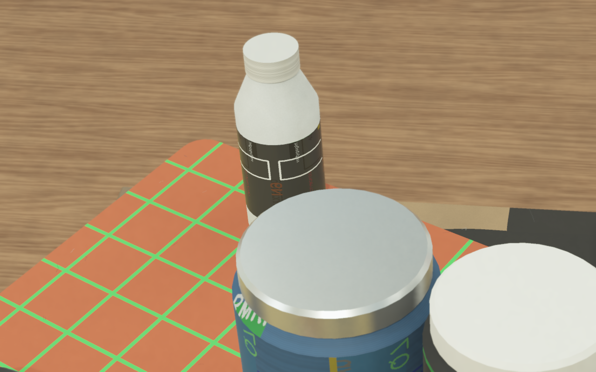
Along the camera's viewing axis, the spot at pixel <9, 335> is 74.4 cm out.
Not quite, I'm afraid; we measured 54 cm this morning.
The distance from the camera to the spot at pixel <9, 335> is 54 cm.
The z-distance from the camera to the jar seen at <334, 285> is 39.7 cm.
